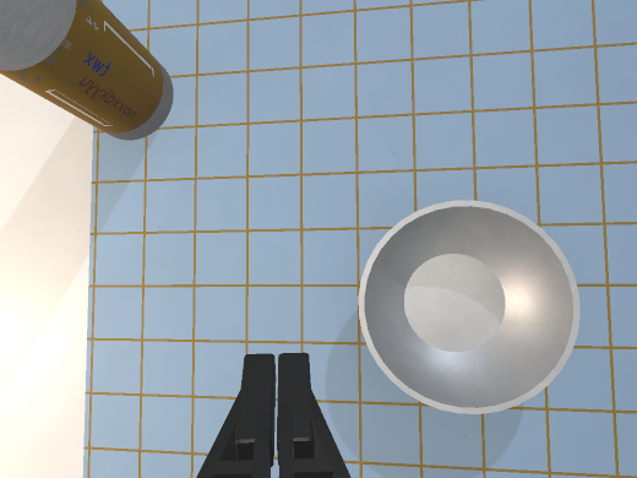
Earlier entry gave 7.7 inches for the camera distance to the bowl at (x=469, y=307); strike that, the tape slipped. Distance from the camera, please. Approximately 10.2 inches.
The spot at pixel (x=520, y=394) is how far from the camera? Approximately 8.9 inches.
